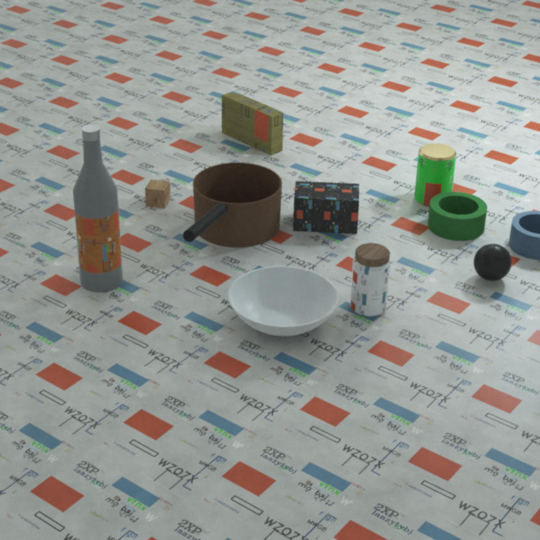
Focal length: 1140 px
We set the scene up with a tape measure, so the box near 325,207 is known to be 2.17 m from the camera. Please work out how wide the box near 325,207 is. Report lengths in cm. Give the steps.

Depth ≈ 217.0 cm (as stated)
Edges: (294, 206), (358, 208)
Size in pixels = √((358 - 294)² + (208 - 206)²) = 64 px
Physical size = depth · size in pixels / focal length = 217.0 · 64 / 1140 = 12.2 cm
